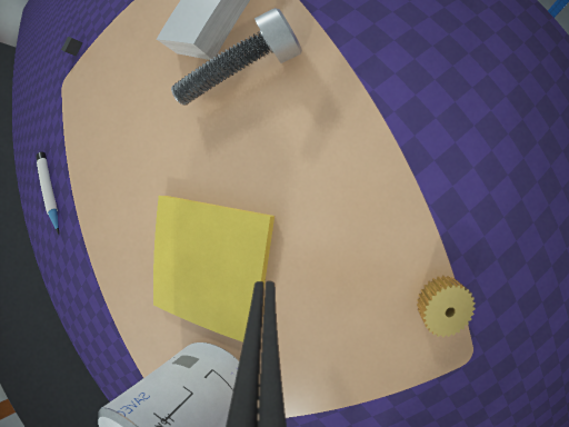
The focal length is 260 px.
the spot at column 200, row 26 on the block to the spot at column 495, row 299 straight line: 0.29 m
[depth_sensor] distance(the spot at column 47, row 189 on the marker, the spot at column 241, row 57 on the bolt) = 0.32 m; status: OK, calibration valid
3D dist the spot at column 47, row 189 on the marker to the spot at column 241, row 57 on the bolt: 0.32 m
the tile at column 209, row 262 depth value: 0.18 m
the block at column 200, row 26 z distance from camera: 0.16 m
